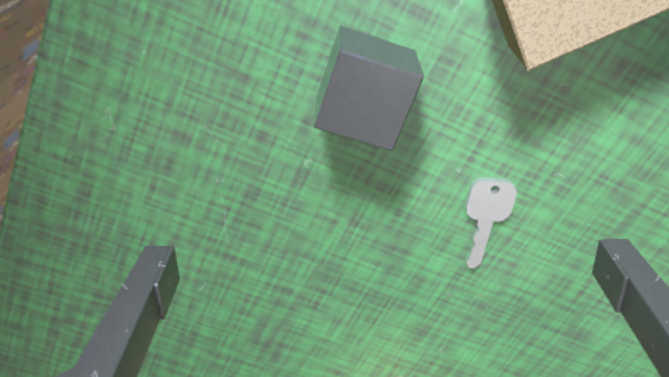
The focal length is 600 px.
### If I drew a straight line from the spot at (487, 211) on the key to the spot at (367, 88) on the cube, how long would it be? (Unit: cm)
9.2 centimeters

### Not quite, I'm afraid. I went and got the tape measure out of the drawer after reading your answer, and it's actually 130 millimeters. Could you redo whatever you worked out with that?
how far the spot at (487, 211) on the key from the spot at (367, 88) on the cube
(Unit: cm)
13 centimeters

